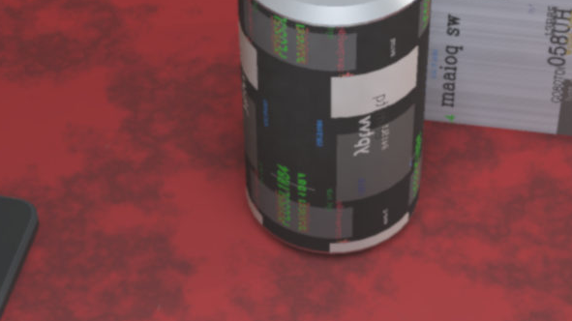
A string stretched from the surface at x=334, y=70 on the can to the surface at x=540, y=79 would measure 12.4 centimeters.
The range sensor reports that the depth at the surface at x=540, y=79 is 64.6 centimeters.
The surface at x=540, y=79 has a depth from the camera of 64.6 centimeters.
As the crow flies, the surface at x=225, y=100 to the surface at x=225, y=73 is 1.5 centimeters.
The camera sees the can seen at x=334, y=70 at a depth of 55.3 centimeters.
